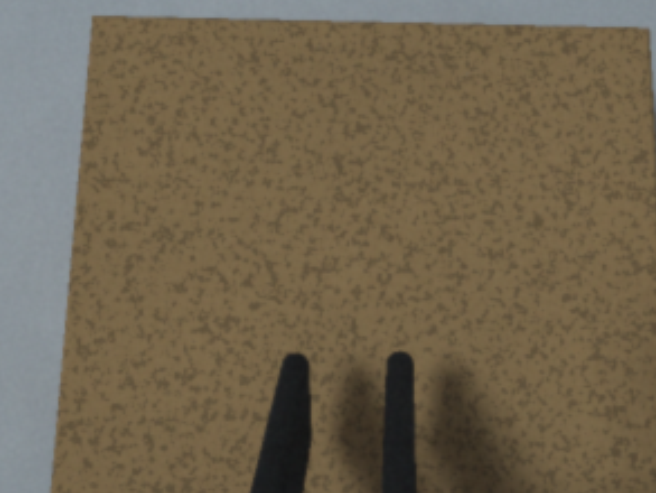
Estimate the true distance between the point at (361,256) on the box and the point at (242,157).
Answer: 2.5 cm
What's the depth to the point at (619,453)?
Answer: 17.2 cm
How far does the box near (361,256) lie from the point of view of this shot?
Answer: 17.9 cm
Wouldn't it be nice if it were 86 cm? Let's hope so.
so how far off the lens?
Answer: 17.9 cm
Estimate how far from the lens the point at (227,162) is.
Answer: 18.2 cm
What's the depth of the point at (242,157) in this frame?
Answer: 18.2 cm
